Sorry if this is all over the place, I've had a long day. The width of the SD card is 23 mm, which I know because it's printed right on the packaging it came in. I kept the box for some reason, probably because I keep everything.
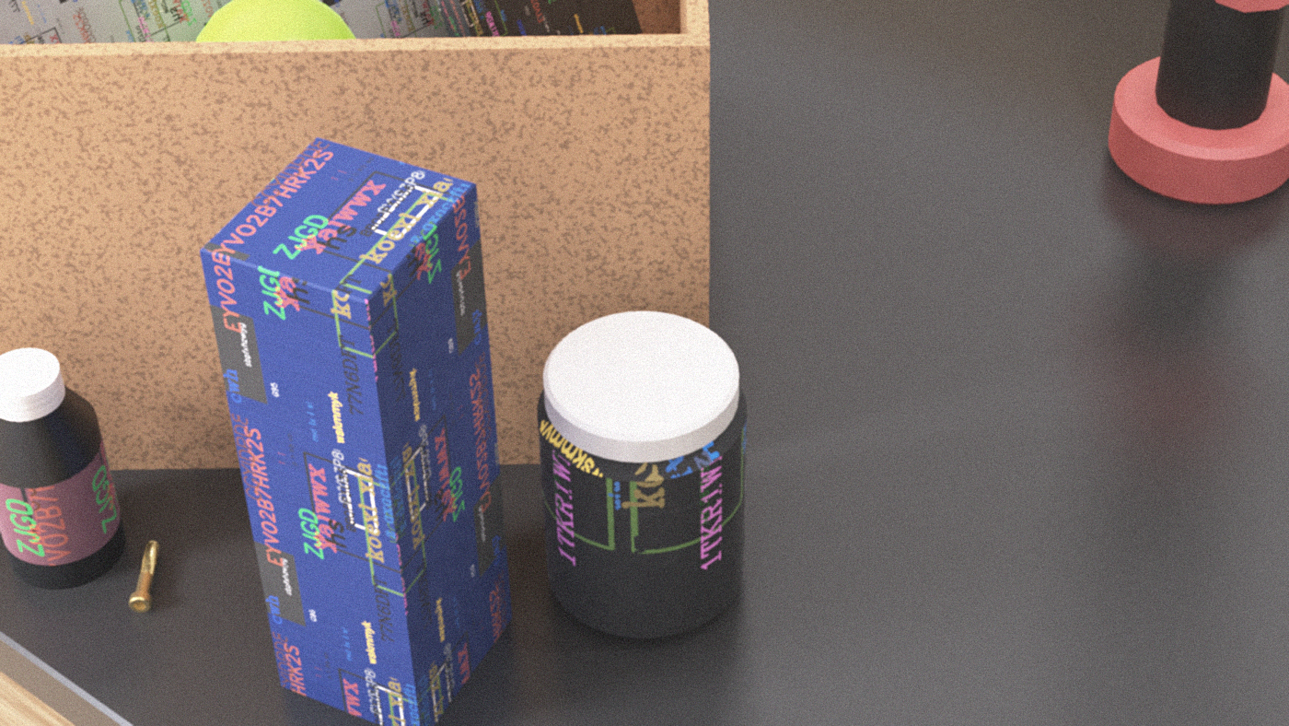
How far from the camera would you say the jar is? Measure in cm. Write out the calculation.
Physical size: about 8.1 cm
Edges: (541, 474), (745, 474)
Size in pixels = 745 - 541 = 204 px
Focal length: about 2230 px
Distance = focal length * physical size / size in pixels = 2230 * 8.1 / 204 = 88.5 cm
